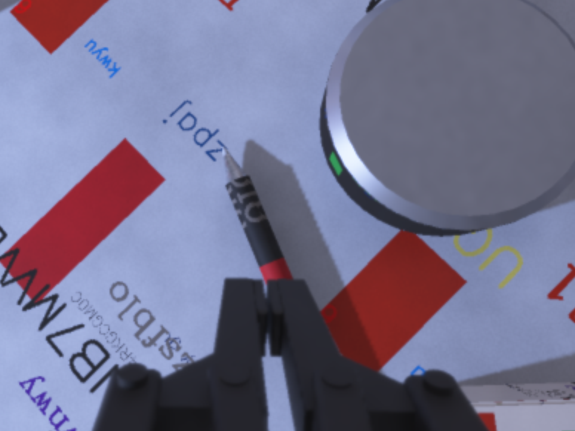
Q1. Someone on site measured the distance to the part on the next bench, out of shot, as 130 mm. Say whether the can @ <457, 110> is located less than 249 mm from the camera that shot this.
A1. Yes.

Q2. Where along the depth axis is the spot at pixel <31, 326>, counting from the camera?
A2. 200 mm.

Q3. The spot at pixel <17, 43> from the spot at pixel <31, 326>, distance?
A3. 120 mm.

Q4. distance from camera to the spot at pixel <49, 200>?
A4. 206 mm.

